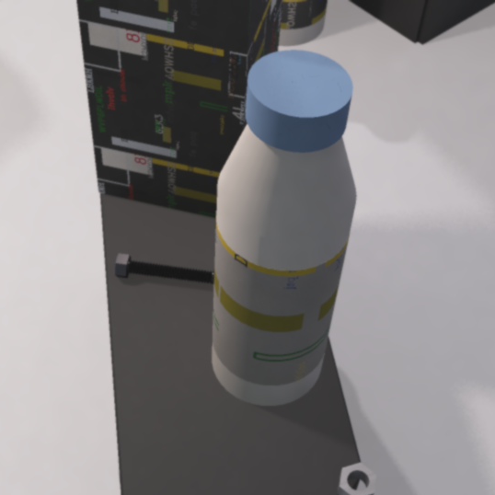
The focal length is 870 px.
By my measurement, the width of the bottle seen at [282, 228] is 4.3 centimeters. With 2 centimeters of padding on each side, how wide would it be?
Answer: 8.3 centimeters
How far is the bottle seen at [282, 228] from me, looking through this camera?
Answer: 26.5 centimeters
